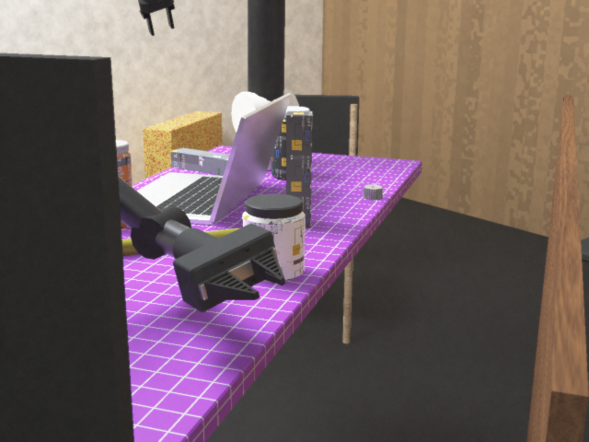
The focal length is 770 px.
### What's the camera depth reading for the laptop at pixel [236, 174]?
About 133.3cm from the camera.

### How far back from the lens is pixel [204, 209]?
Roughly 135.7cm from the viewpoint.

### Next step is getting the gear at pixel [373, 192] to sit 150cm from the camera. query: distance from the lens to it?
Somewhere near 146.5cm.

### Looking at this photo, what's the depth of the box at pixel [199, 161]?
Around 167.9cm.

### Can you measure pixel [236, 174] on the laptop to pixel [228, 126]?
Roughly 348.3cm in a straight line.

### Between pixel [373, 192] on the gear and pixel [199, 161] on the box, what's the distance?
Just about 42.3cm.

